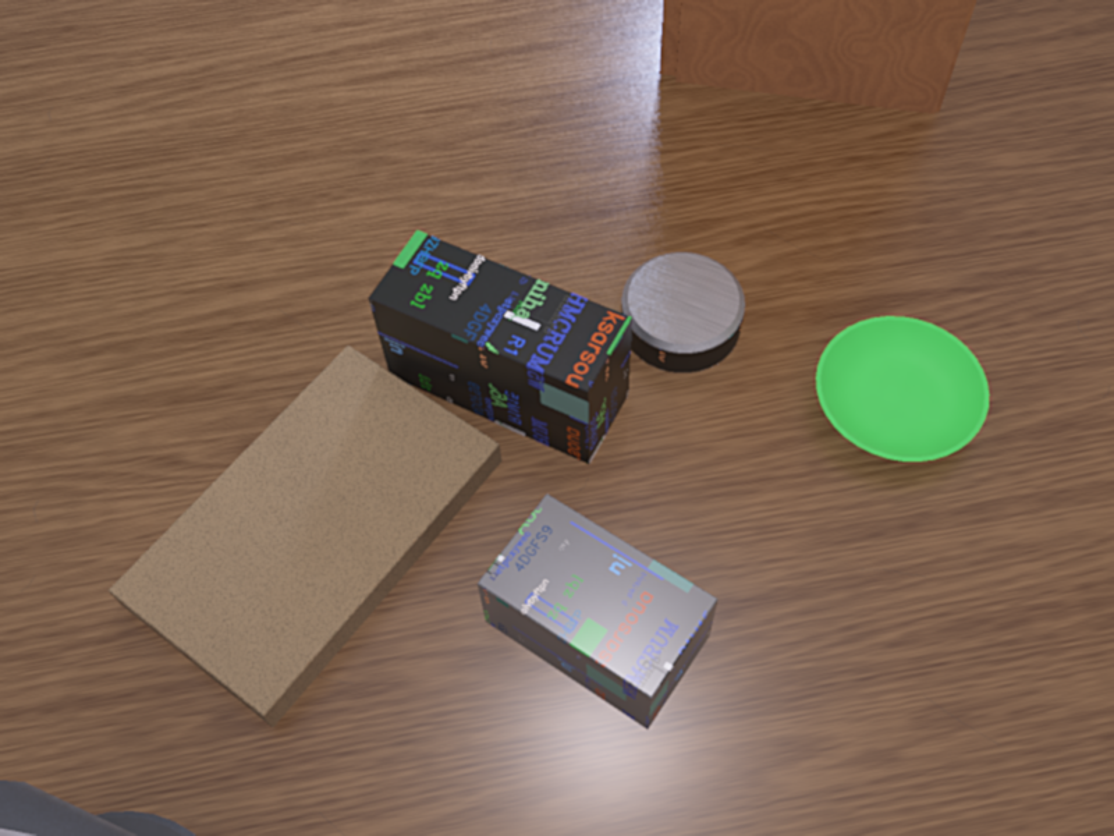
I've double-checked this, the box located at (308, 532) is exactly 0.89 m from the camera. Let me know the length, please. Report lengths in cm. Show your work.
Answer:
Distance = 89.0 cm (your figure)
Edges: (189, 660), (419, 393)
Size in the image = sqrt((419 - 189)^2 + (660 - 393)^2) = 352 px
Focal length: about 1220 px
Physical size = distance * size in the image / focal length = 89.0 * 352 / 1220 = 25.7 cm
